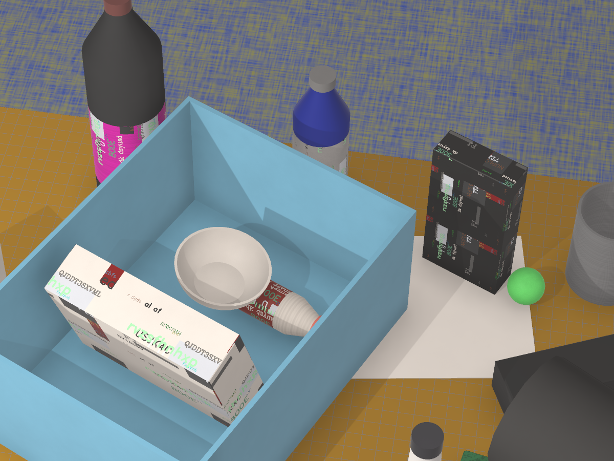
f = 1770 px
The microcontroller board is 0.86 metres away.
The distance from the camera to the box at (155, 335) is 1.79 metres.
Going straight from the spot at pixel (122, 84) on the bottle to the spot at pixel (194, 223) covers 0.23 metres.
